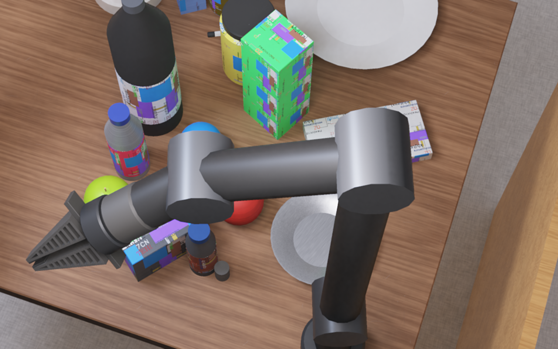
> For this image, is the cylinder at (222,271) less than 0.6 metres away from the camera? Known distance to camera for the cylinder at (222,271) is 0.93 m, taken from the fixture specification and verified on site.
no
